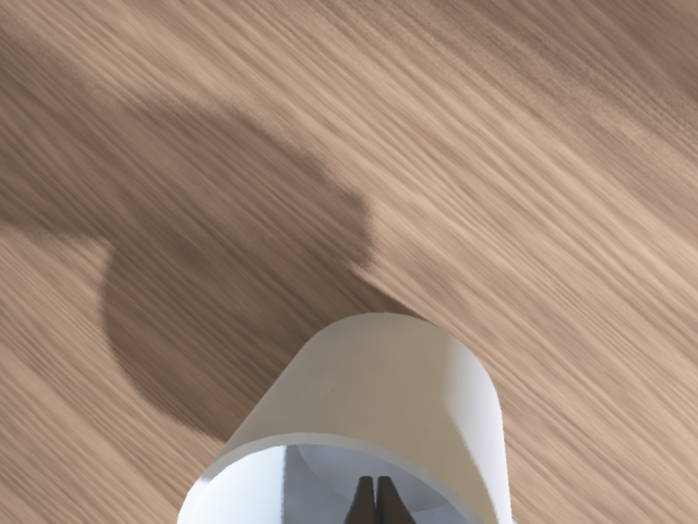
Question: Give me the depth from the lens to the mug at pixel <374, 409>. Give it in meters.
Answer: Approx. 0.14 meters

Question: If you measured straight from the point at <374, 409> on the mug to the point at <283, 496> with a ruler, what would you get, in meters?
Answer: Approx. 0.09 meters

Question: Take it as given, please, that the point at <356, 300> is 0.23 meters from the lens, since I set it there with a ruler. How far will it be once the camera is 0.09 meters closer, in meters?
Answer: 0.14 meters

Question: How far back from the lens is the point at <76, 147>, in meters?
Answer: Approx. 0.24 meters

